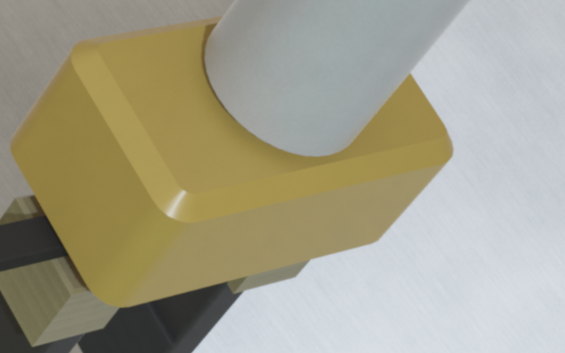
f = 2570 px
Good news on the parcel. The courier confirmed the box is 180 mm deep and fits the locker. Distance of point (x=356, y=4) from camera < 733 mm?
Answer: yes
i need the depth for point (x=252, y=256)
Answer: 631 mm
